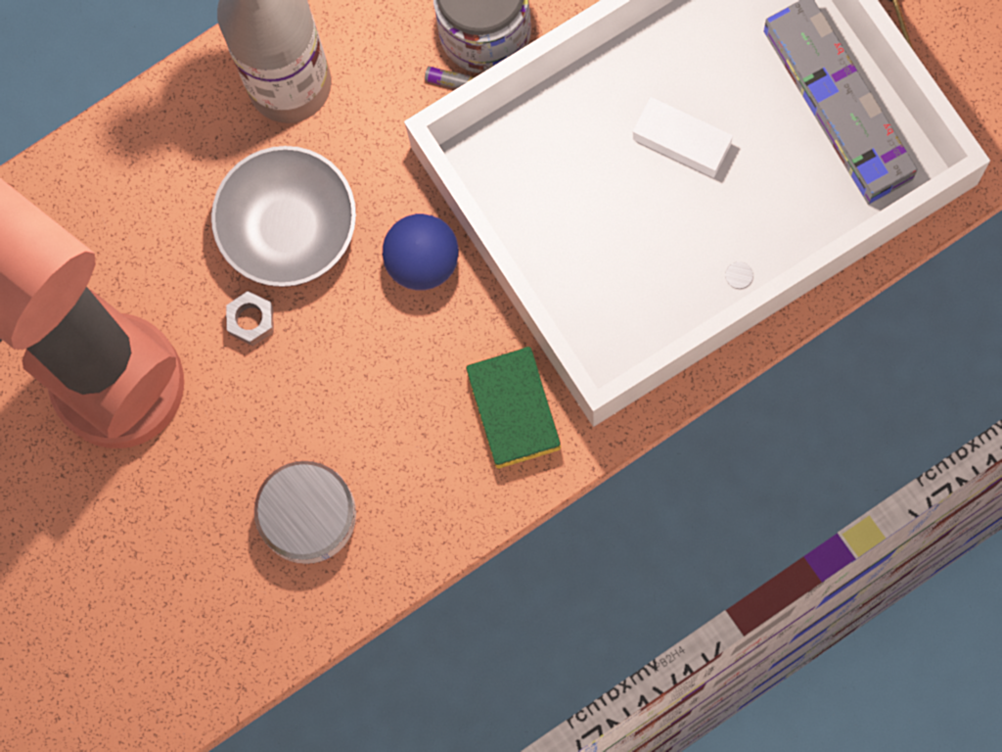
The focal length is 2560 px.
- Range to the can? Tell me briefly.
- Somewhere near 218 centimetres.
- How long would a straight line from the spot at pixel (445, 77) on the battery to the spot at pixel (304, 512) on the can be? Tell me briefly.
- It comes to 41 centimetres.
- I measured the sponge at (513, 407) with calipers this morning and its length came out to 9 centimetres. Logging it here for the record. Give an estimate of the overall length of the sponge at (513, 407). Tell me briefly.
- According to the information above, 9 centimetres.
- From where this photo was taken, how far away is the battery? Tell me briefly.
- It's 218 centimetres away.
